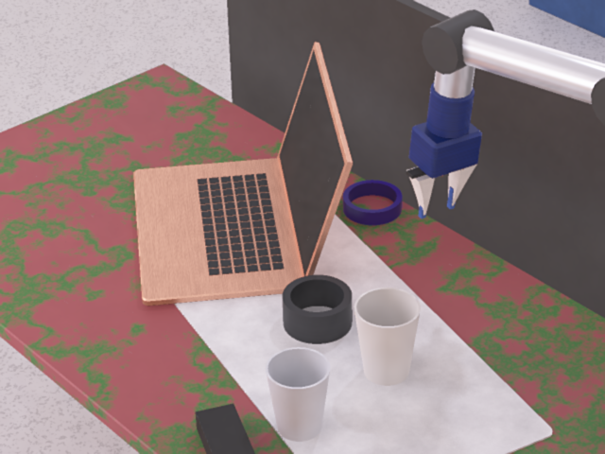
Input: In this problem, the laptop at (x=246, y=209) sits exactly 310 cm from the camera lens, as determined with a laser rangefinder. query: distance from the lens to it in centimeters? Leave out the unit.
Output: 310
